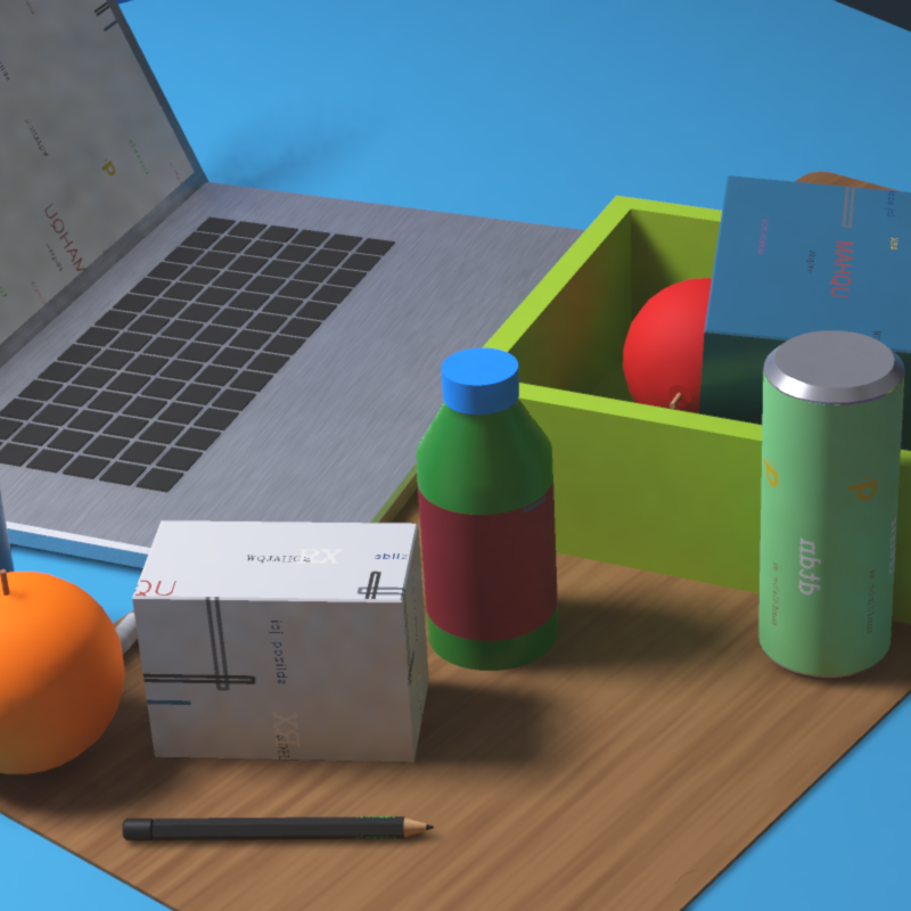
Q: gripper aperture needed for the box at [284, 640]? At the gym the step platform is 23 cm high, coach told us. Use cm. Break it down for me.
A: Distance ≈ 92.7 cm
Endpoints: (137, 639), (425, 643)
Span in pixels = √((425 − 137)² + (643 − 639)²) = 288 px
Focal length ≈ 2420 px
Physical span = distance × span in pixels ÷ focal length = 92.7 × 288 ÷ 2420 = 11.0 cm
